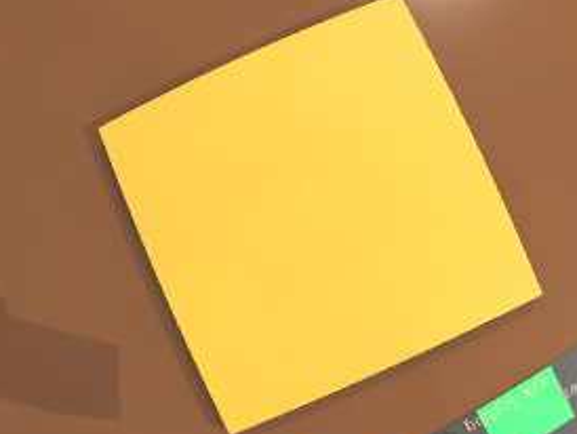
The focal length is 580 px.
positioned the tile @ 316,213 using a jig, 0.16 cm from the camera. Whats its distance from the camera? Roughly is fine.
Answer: About 16 cm, going by the photo. Is 0.16 cm a typo?
